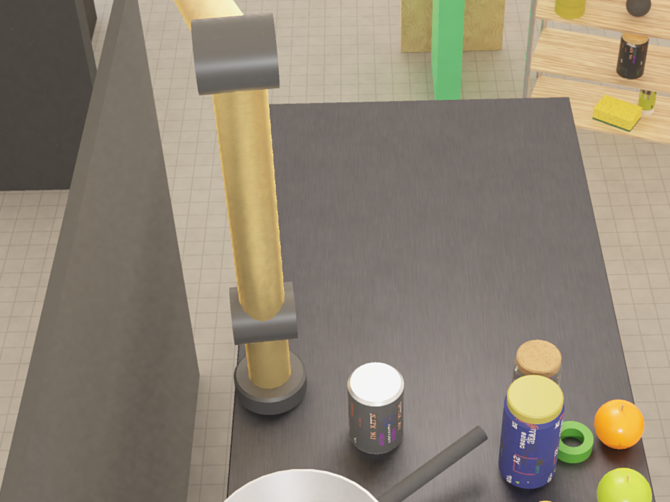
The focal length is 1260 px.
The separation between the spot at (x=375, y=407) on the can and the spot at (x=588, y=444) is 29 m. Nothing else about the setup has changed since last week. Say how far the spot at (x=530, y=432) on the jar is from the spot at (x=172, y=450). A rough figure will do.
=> Roughly 101 centimetres.
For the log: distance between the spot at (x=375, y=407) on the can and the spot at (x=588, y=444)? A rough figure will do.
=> It looks closer to 29 centimetres, so I'd double-check that 29 m.
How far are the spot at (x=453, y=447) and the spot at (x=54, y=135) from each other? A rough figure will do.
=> 182 centimetres
